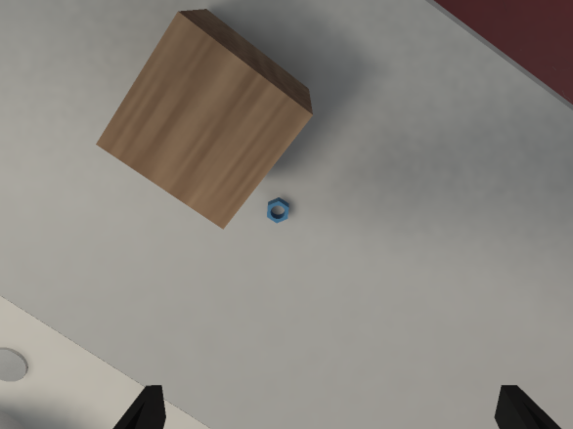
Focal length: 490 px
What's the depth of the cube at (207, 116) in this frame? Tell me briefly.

Roughly 6.2 inches.

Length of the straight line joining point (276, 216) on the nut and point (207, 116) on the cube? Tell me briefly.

~3.1 inches

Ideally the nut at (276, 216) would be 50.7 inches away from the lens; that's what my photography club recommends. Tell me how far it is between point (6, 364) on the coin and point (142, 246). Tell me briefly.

I'd say 4.2 inches.

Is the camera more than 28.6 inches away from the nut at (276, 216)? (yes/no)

no

